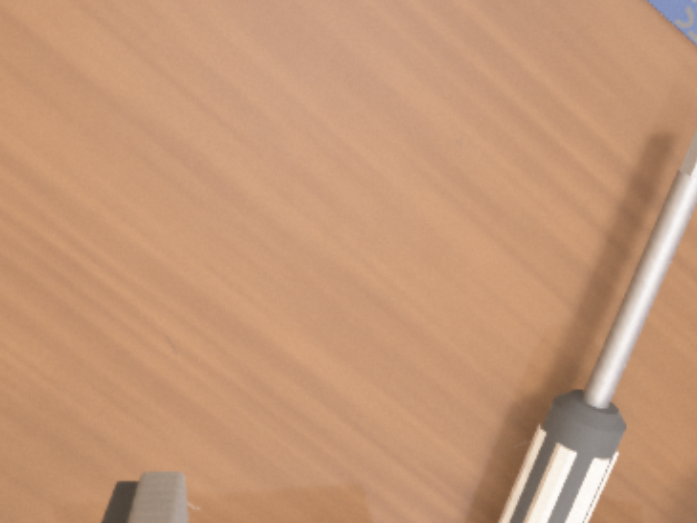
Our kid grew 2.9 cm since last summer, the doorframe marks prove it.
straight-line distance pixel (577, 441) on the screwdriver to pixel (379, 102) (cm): 9
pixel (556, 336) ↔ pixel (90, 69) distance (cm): 12.4
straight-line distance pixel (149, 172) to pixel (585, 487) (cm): 12.3
